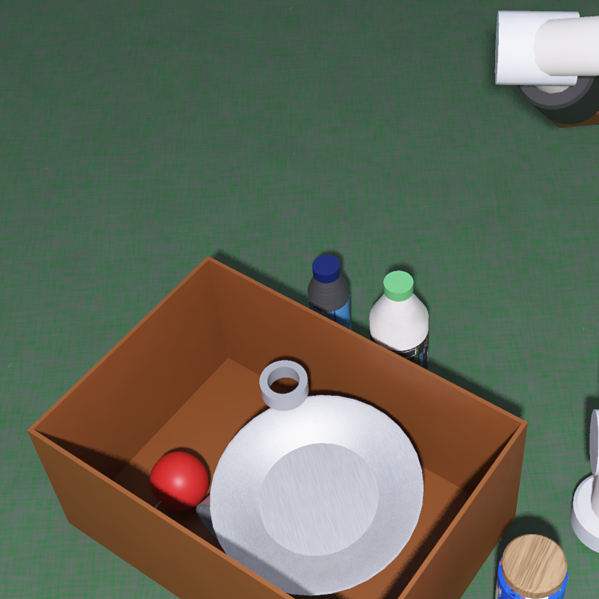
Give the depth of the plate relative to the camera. Approx. 42.8in.
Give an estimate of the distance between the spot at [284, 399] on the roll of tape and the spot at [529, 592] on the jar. Approx. 12in.
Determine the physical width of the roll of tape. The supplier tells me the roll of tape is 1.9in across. 1.9in.
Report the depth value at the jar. Approx. 38.5in.
